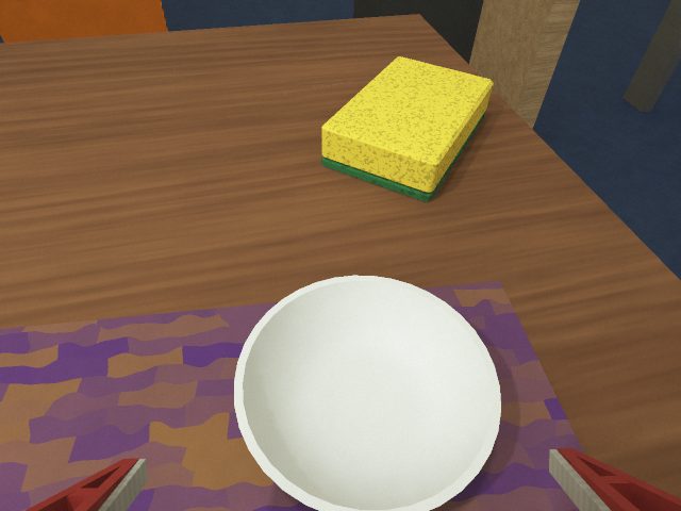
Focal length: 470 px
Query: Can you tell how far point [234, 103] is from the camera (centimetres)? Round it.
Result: 34 cm
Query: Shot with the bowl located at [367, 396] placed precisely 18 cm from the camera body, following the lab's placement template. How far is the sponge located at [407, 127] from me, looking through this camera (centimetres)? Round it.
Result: 27 cm
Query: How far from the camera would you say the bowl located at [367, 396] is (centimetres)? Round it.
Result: 18 cm
